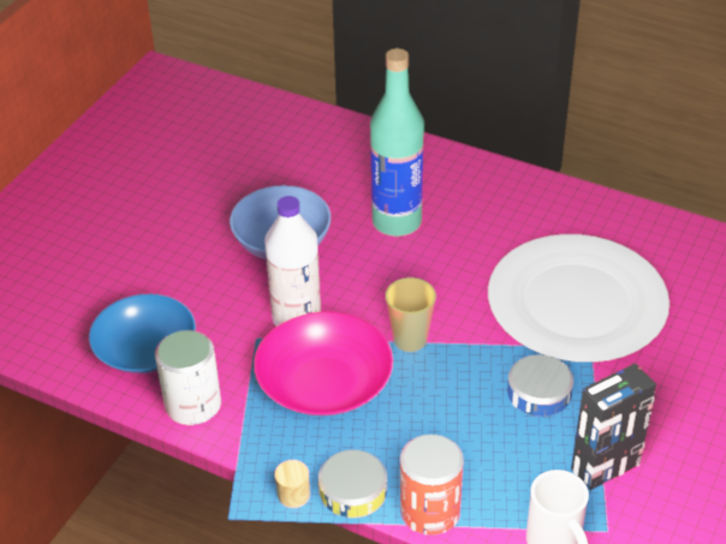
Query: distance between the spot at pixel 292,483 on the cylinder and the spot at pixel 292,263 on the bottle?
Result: 0.31m
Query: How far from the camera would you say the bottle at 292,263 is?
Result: 1.8m
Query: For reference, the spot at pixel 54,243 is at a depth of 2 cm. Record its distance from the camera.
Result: Roughly 2.04m. The 2 cm figure must have the wrong number or unit.
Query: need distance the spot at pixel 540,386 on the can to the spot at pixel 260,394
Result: 0.37m
